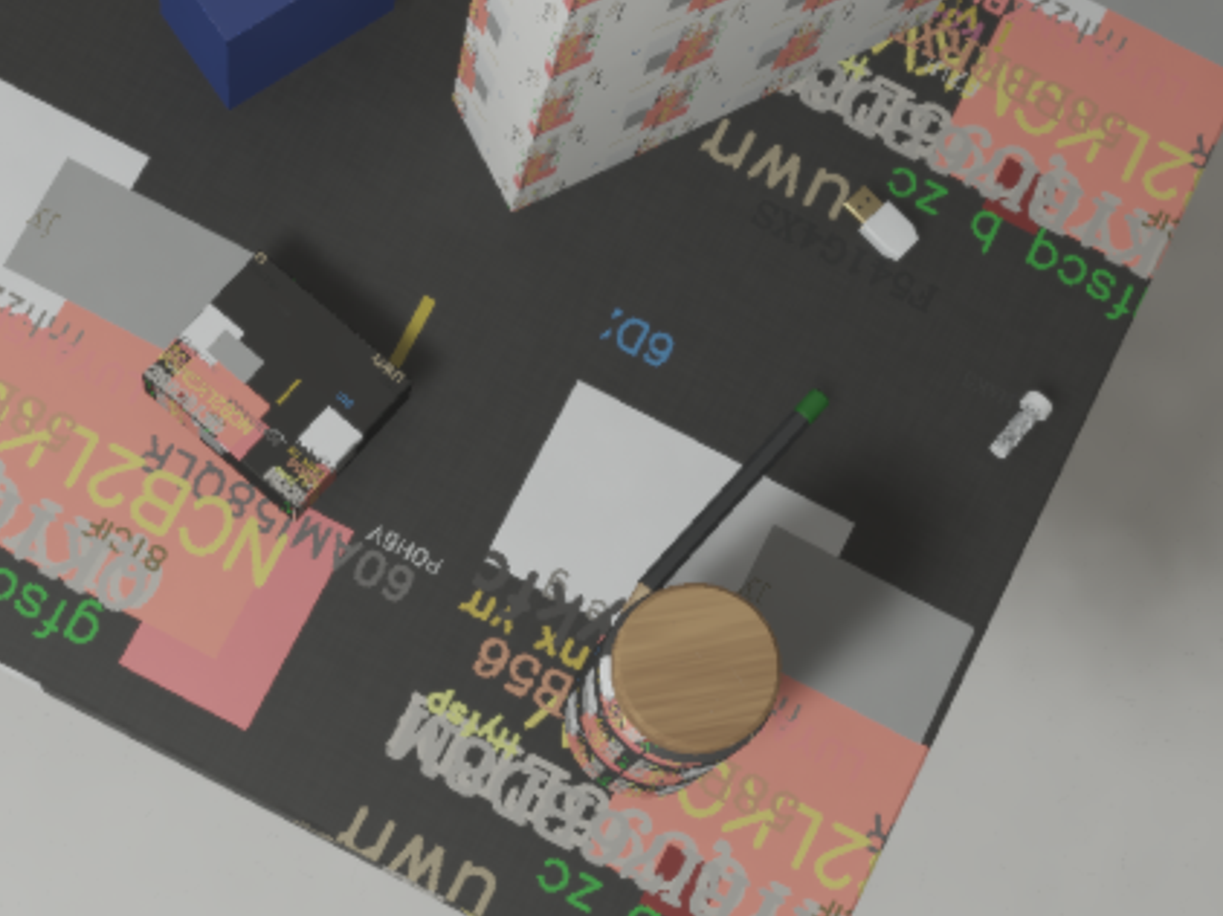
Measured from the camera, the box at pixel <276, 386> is 104.9 centimetres away.
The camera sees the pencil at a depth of 107.3 centimetres.
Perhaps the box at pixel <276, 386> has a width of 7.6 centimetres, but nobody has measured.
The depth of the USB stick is 110.4 centimetres.
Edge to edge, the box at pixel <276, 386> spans 8.4 centimetres.
